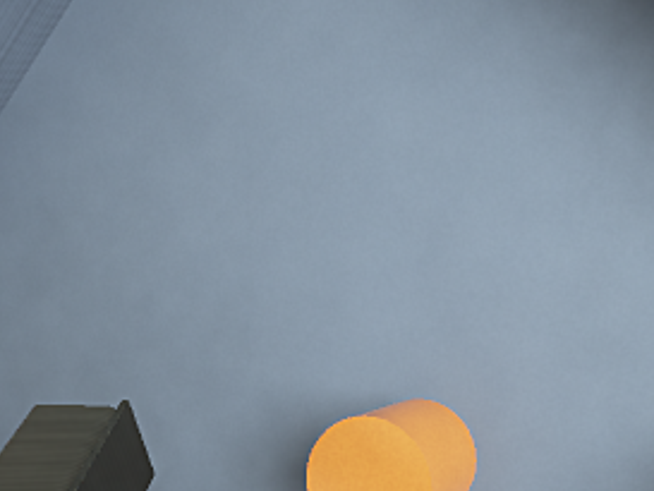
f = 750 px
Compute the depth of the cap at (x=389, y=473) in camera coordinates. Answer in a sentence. That's 12.4 centimetres.
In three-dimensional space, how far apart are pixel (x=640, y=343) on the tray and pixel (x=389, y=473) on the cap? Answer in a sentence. My estimate is 5.1 centimetres.
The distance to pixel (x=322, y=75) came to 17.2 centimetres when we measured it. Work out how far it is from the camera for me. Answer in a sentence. The depth is 17.2 centimetres.
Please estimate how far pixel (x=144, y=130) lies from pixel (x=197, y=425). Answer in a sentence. It comes to 7.1 centimetres.
